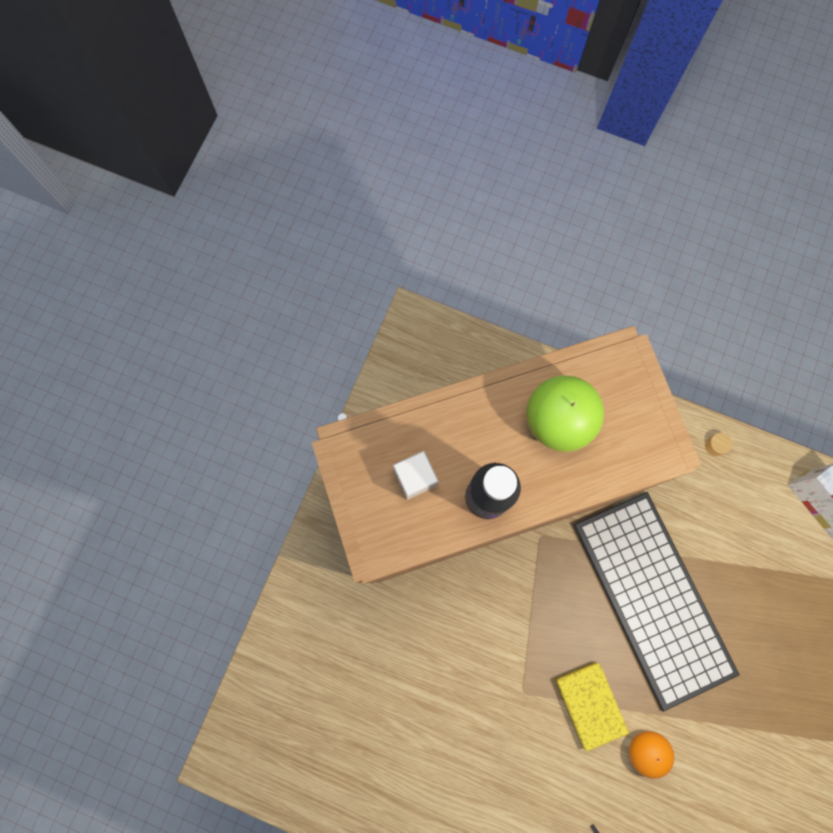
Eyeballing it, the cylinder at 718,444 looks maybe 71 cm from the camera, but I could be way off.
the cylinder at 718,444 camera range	118 cm
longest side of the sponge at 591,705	11 cm
